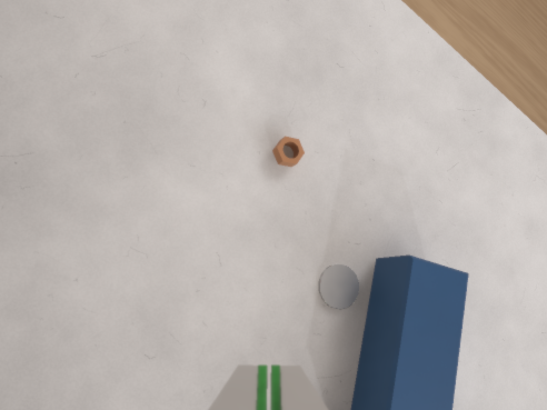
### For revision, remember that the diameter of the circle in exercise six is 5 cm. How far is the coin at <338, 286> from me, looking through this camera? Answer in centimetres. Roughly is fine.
The coin at <338, 286> sits 24 cm from the camera.

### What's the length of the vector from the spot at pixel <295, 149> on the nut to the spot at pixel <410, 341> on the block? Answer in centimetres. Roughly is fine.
Measured point to point, the spot at pixel <295, 149> on the nut and the spot at pixel <410, 341> on the block are 11 cm apart.

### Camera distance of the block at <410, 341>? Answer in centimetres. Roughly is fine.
The block at <410, 341> sits 22 cm from the camera.

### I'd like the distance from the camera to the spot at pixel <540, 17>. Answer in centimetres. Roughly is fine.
In camera coordinates, the spot at pixel <540, 17> has a depth of 149 cm.

